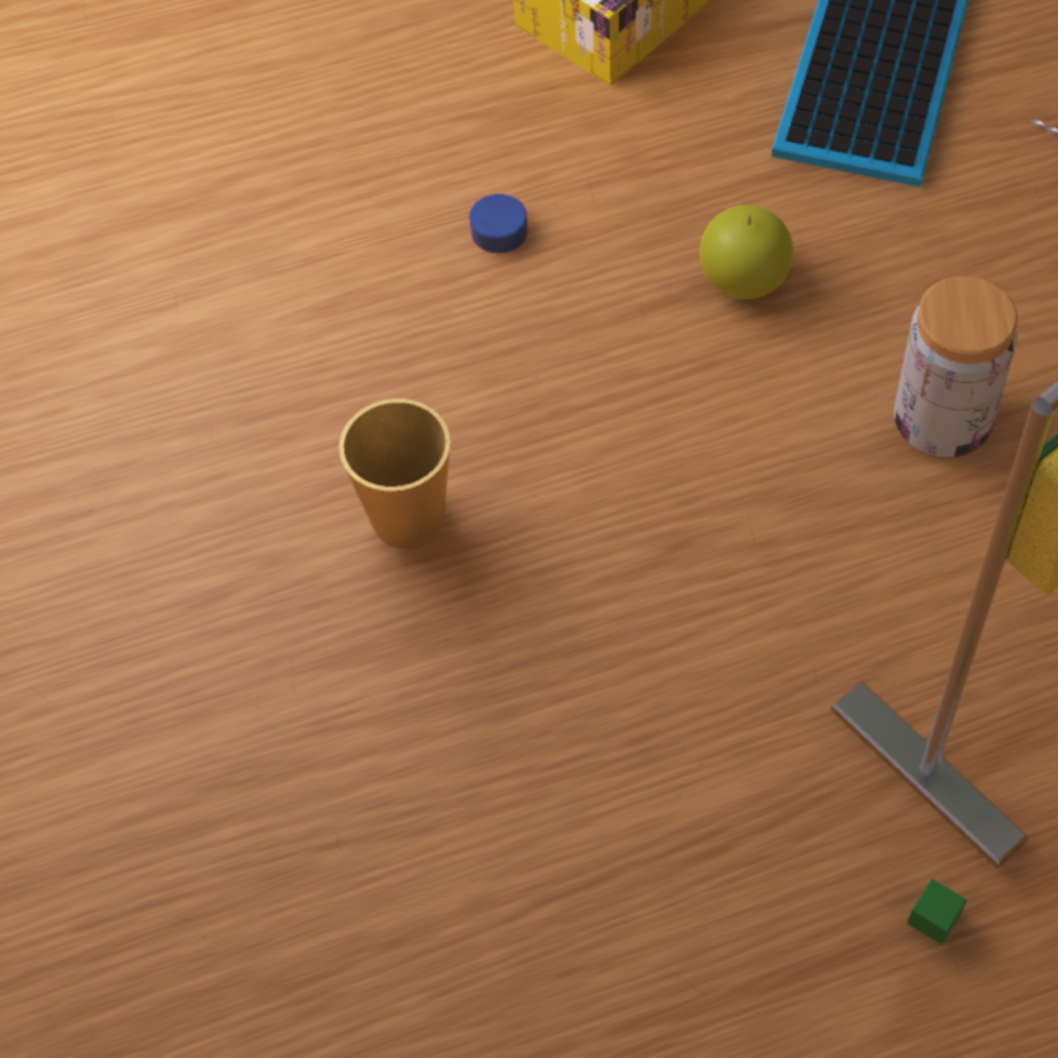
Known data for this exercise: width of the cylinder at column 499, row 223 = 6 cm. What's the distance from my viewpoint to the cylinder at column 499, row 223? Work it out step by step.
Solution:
True size = 6.0 cm, as given
Edges: (470, 223), (526, 223)
Apparent size = 526 - 470 = 56 px
Focal length ≈ 1940 px
Distance from the camera = focal length * true size / apparent size = 1940 * 6.0 / 56 = 207.9 cm
